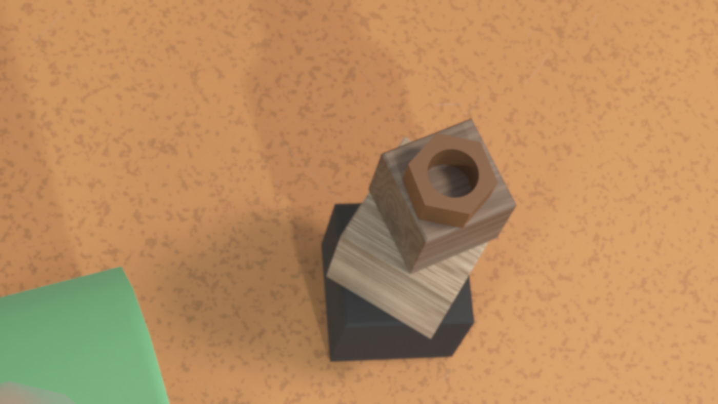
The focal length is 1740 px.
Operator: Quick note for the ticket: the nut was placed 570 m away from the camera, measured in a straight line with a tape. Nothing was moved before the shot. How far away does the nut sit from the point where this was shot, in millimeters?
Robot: 570 m can't be right. It looks like about 571 millimeters.
